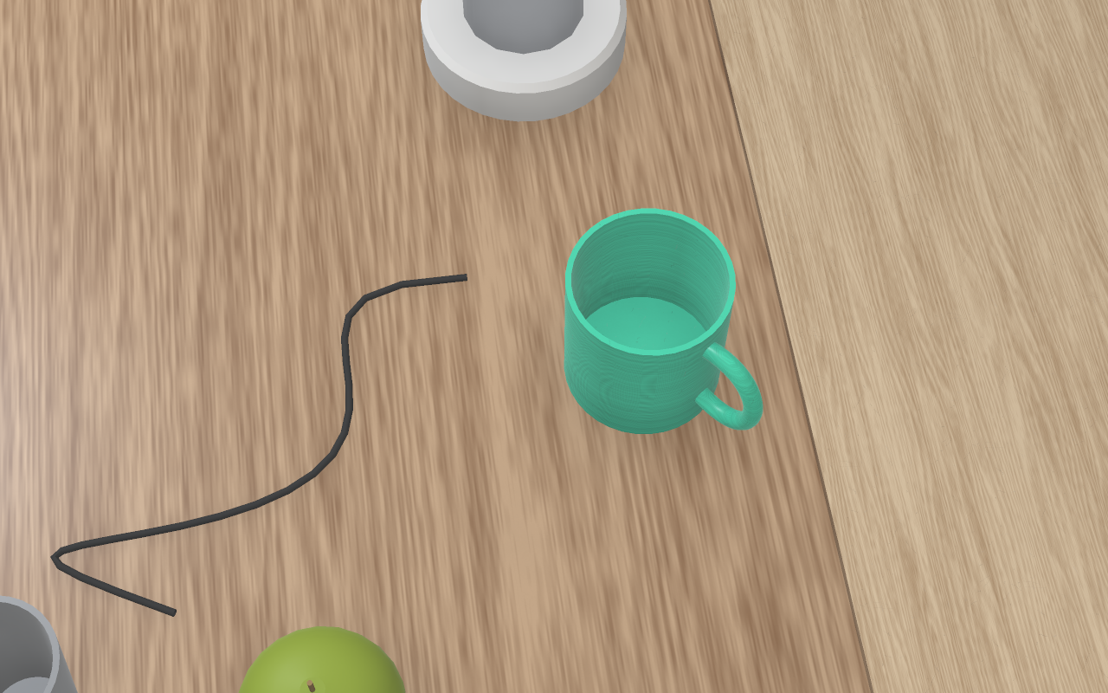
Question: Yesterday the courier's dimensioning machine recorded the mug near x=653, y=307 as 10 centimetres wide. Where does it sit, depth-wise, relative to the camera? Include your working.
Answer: Actual size = 10.0 cm, as given
Edge pixels: (564, 324), (729, 318)
Size in the image = √((729 − 564)² + (324 − 318)²) = 165 px
Focal length ≈ 1700 px
Distance from the camera = focal length × actual size ÷ size in the image = 1700 × 10.0 ÷ 165 = 103.0 cm
